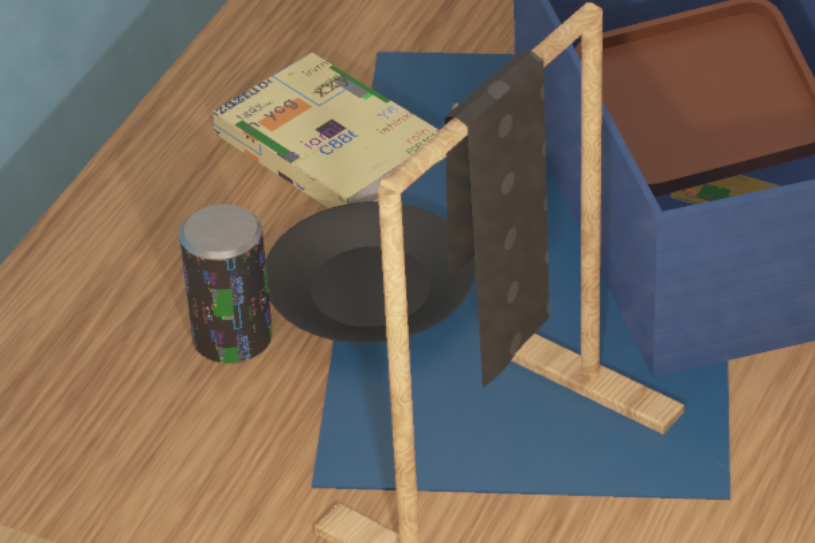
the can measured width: 0.07 m.
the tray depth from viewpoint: 2.27 m.
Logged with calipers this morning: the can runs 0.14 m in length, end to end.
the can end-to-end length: 0.14 m.
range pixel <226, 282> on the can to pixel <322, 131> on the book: 0.3 m.
